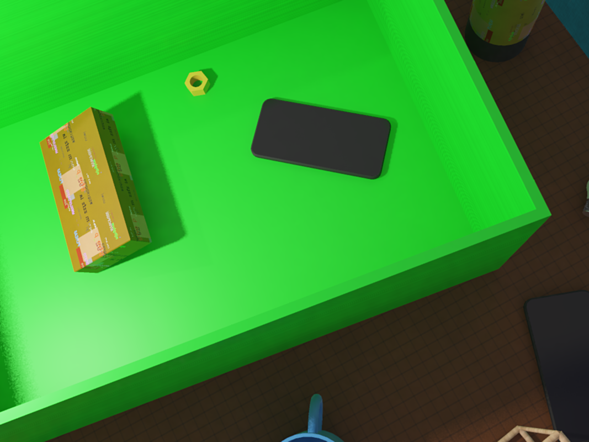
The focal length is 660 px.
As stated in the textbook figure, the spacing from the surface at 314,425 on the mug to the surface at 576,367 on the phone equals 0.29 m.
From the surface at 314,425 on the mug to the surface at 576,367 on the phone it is 0.29 m.
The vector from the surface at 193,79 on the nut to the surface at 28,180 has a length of 0.24 m.
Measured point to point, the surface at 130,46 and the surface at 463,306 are 0.489 m apart.
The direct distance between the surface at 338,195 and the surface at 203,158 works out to 0.172 m.
